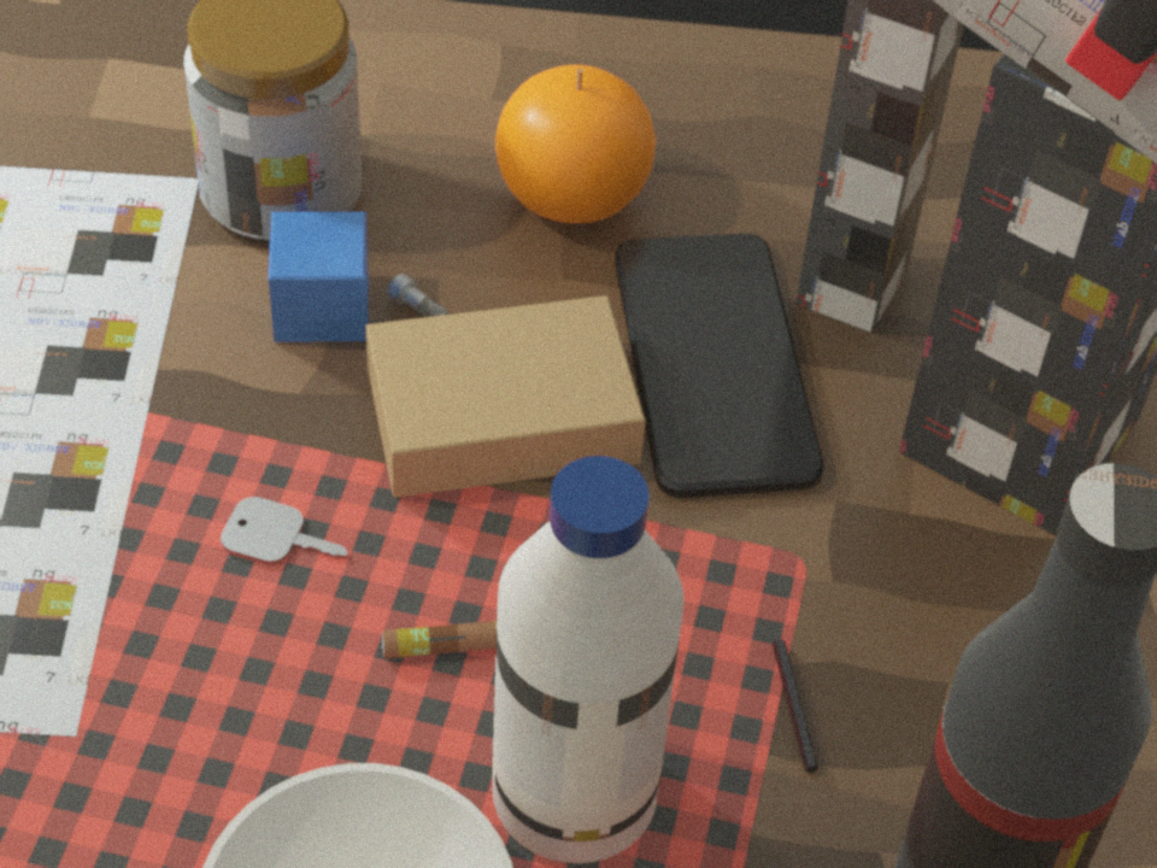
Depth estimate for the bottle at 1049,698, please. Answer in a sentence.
The depth is 64.1 cm.
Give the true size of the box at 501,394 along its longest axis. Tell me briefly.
around 10.4 cm
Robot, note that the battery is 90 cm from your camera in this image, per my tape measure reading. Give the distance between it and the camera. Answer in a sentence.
No need to estimate: it's 90 cm.
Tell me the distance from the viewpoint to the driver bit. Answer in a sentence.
It's 89.3 cm away.
